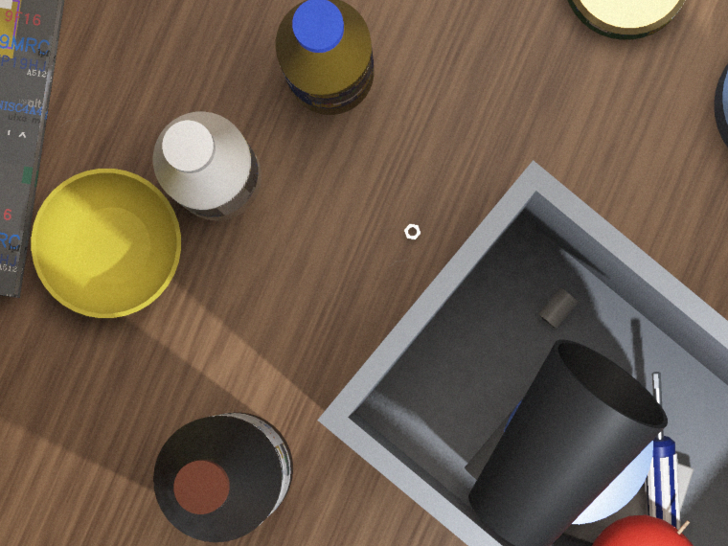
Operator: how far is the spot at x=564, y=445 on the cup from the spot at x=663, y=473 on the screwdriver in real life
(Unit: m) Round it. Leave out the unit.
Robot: 0.2
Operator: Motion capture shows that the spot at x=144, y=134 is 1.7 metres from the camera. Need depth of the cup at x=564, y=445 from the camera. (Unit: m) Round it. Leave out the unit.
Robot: 1.5
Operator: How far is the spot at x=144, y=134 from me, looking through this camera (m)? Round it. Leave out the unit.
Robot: 1.7
